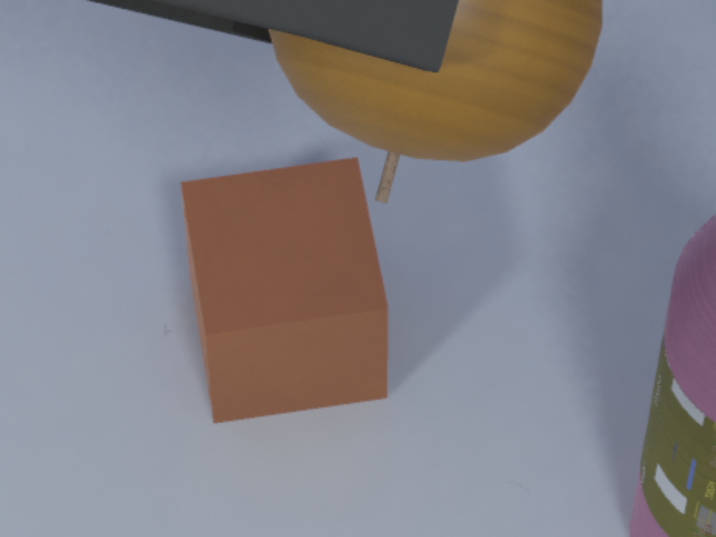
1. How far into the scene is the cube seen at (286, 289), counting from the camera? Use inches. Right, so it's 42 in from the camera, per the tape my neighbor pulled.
42 in
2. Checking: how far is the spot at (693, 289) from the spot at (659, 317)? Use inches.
8.6 in
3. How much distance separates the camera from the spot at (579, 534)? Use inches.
42.9 in
